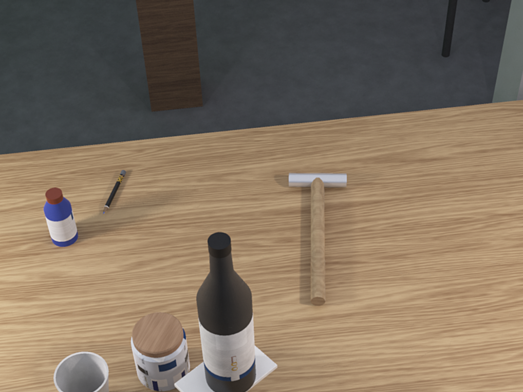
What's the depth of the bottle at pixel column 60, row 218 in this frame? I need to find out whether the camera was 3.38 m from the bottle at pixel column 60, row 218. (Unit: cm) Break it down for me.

True size ≈ 4.9 cm
Endpoints: (46, 220), (72, 213)
Size in pixels = √((72 - 46)² + (220 - 213)²) = 27 px
Focal length ≈ 960 px
Depth = focal length × true size / size in pixels = 960 × 4.9 / 27 = 174.2 cm
